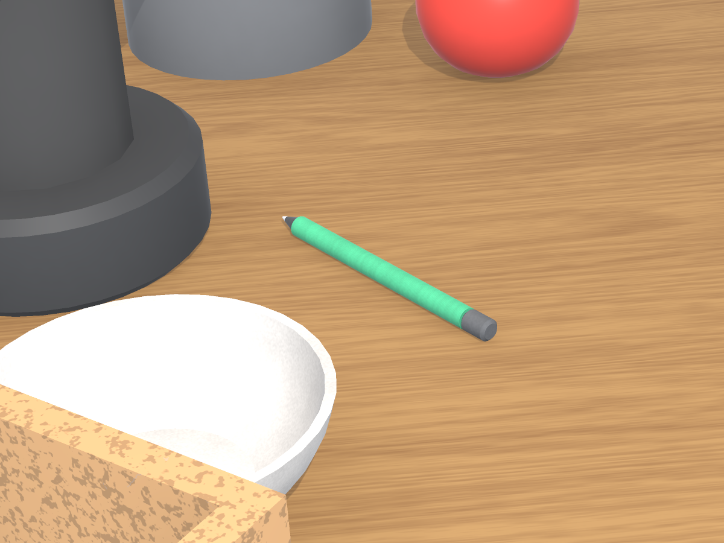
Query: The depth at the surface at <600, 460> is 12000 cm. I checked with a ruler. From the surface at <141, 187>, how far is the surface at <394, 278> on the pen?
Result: Around 8.4 cm
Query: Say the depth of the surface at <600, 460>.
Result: Roughly 48.5 cm. The 12000 cm figure must have the wrong number or unit.
